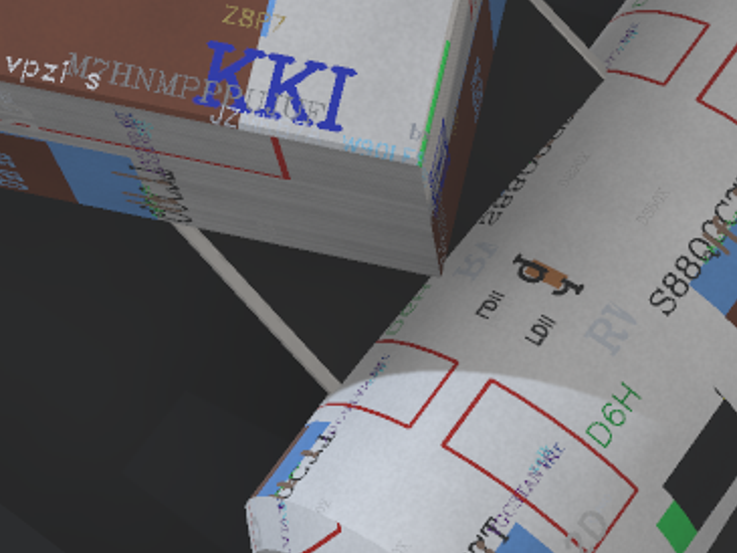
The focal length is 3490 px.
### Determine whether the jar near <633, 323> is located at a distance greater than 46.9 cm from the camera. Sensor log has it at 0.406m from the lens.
Nope.

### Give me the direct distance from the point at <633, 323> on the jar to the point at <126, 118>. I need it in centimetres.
Roughly 6.8 cm.

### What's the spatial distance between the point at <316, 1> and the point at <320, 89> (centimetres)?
Roughly 1 cm.

